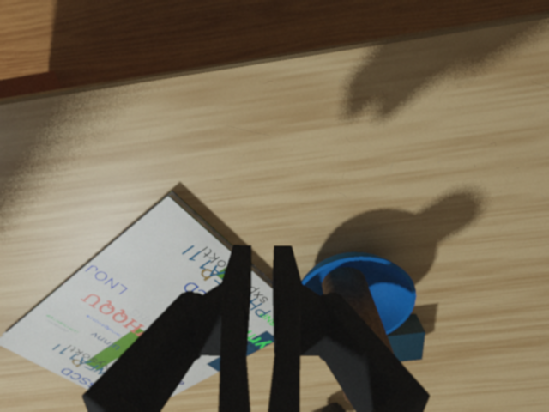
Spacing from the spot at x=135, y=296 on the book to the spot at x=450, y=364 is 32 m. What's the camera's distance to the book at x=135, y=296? 24.9cm
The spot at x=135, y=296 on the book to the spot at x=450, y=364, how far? 32 m can't be right. It looks like about 31.6cm.
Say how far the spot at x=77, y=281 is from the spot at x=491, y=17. 117.8cm
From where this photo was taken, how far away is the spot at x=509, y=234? 23.1cm
